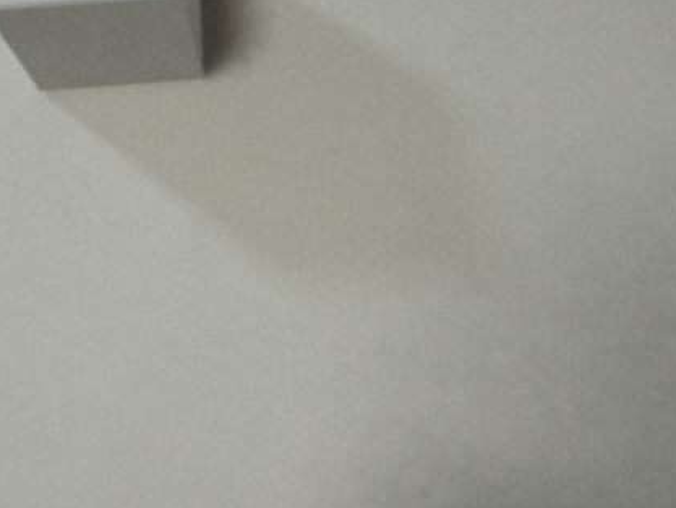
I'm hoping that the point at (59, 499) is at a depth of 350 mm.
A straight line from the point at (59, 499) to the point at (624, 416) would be 167 mm long.
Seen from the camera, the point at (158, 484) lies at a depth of 262 mm.
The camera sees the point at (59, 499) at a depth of 260 mm.
